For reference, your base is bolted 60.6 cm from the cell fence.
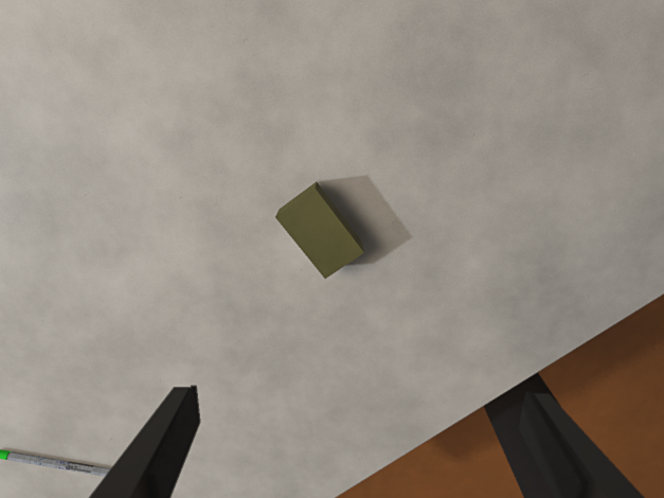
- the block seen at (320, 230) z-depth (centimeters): 33.1
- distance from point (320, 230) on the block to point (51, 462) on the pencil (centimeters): 34.9
